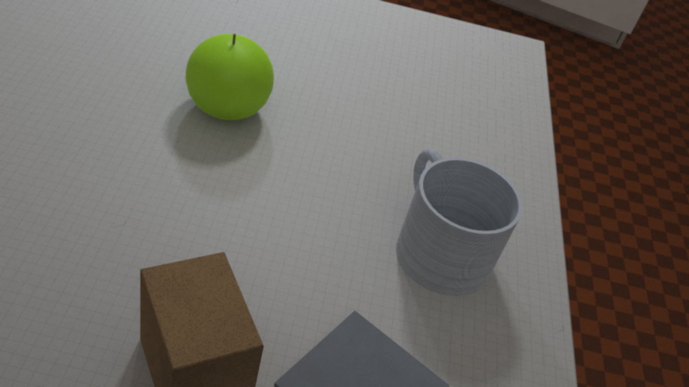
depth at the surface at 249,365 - 46.9 cm
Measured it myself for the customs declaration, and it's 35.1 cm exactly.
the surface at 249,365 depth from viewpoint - 35.1 cm
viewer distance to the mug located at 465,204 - 49.4 cm
